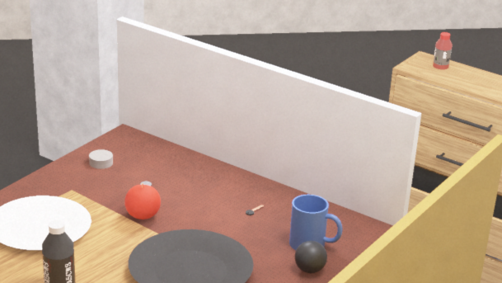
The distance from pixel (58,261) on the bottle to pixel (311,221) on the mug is 0.51 meters.
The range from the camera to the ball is 2.19 meters.
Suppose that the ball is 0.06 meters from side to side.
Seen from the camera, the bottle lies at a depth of 1.99 meters.
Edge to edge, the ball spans 0.06 meters.
